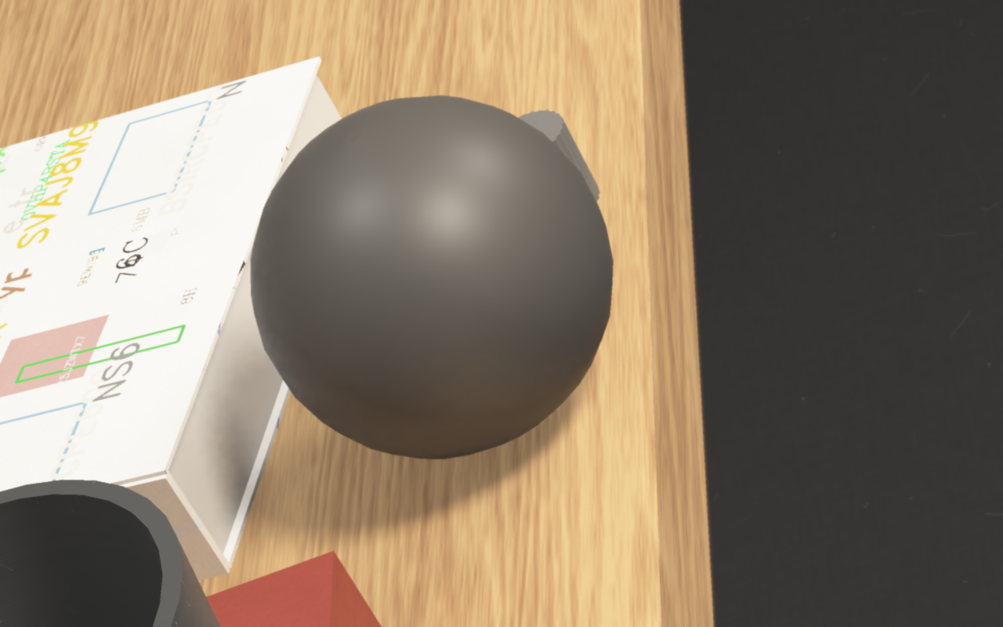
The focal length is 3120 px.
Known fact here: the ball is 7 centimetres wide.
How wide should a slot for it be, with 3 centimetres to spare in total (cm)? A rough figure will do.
That would be 10 centimetres.

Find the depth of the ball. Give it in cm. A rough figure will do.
The depth is 58 centimetres.

